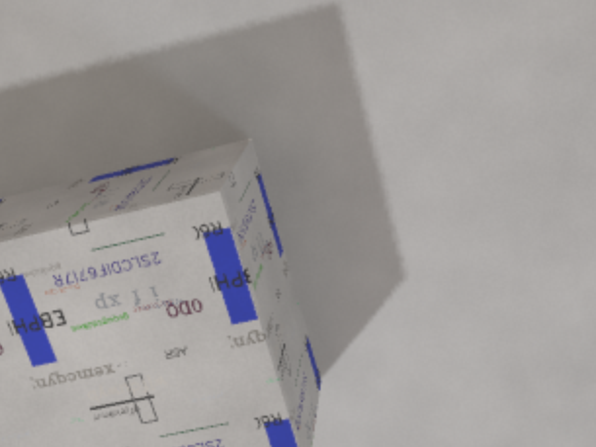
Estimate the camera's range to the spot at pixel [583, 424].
0.295 m or so.
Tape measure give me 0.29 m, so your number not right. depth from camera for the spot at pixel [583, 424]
The stated value is 0.29 m.
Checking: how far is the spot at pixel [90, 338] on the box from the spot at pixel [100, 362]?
I get 0.007 m.
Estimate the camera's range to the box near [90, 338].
0.238 m from the camera.
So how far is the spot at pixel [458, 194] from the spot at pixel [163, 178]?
Straight line: 0.086 m.
